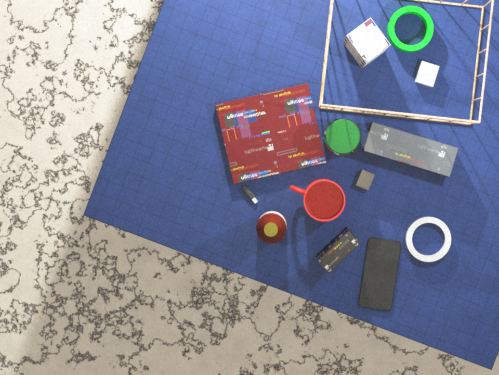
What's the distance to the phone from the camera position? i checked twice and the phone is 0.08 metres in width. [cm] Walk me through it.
Real span ≈ 8.0 cm (given)
Endpoints: (362, 271), (396, 276)
Span in pixels = √((396 - 362)² + (276 - 271)²) = 34 px
Focal length ≈ 1450 px
Depth = focal length · real span / span in pixels = 1450 · 8.0 / 34 = 341.2 cm
